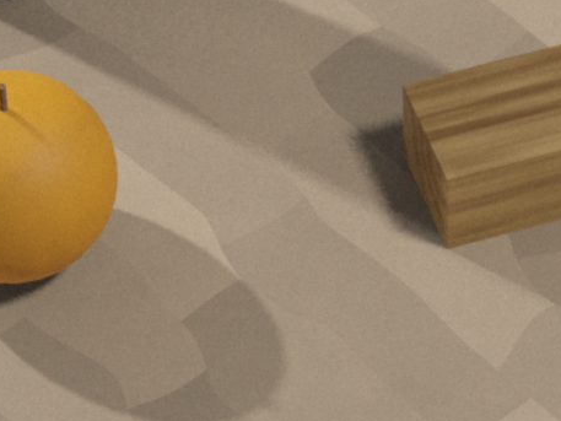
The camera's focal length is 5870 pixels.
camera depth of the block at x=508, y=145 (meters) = 1.84
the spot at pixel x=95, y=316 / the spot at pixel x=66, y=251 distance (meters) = 0.03
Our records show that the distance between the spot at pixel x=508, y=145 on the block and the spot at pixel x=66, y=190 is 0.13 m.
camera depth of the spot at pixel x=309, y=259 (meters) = 1.71
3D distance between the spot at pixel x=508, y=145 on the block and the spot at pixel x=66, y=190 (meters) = 0.13
